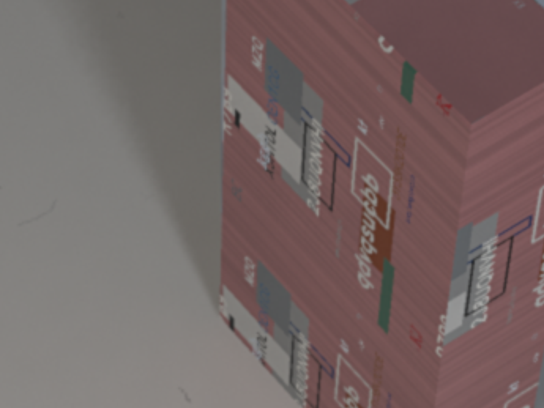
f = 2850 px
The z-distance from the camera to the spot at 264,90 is 71.6cm.
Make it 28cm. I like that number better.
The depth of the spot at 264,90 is 71.6cm.
